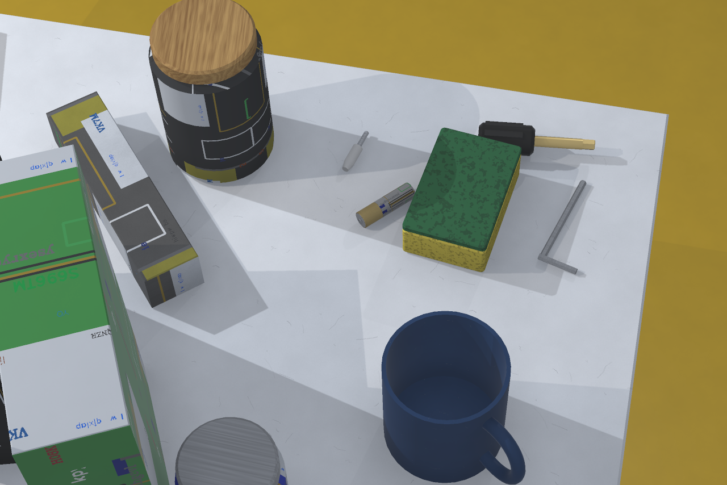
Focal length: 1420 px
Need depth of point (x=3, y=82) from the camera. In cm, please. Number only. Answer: 122.8
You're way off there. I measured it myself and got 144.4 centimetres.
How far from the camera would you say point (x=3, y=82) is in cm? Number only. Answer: 144.4
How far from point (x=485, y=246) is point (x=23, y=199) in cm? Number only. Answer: 45.5
